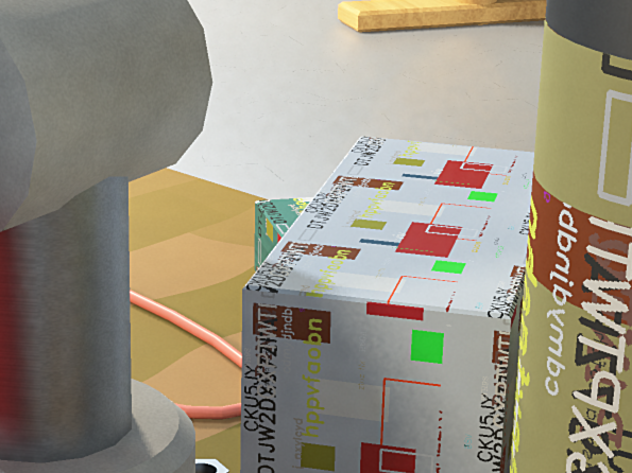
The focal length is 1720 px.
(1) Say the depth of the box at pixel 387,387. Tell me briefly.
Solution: Approximately 15 inches.
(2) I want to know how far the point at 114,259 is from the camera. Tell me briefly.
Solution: 15.4 inches.
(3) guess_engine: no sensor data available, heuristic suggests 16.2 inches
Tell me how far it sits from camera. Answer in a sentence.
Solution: It's about 15.4 inches away.
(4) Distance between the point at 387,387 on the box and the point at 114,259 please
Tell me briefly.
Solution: About 2.7 inches apart.
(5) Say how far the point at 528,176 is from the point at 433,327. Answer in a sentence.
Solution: They're about 4 inches apart.
